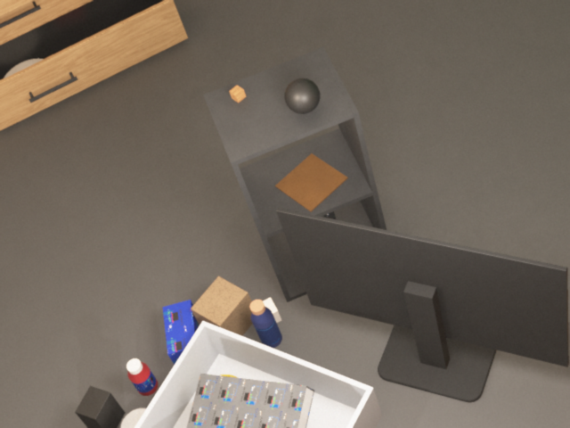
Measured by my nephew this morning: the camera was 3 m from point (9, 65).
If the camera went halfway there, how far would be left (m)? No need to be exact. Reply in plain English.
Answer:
That would be 1.5 m.
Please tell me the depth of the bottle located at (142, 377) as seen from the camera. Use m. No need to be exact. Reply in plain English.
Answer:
The bottle located at (142, 377) has a depth from the camera of 2.2 m.
